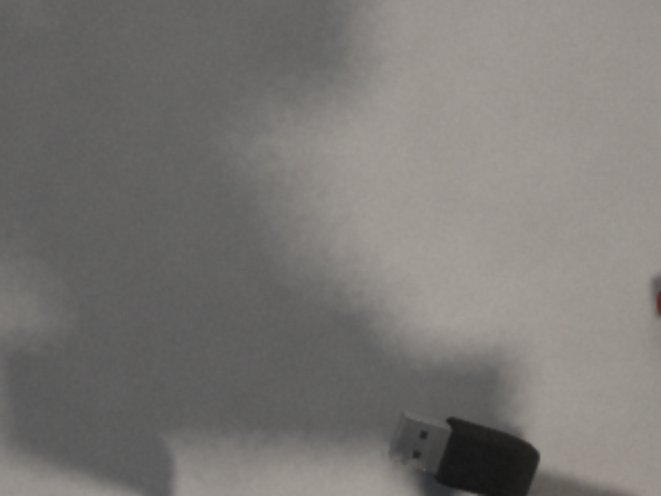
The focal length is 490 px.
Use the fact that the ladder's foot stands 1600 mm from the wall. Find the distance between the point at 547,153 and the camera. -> 123 mm
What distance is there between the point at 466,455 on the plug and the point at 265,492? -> 52 mm
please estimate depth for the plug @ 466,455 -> 113 mm
